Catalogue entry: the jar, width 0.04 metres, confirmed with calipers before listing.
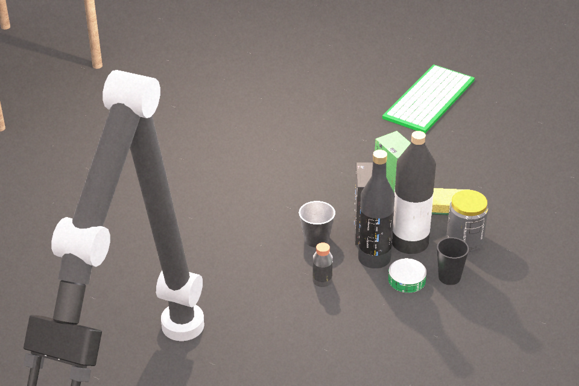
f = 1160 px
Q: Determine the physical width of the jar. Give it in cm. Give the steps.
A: True size ≈ 4.0 cm (as stated)
No estimate is needed, so the answer is 4.0 cm.
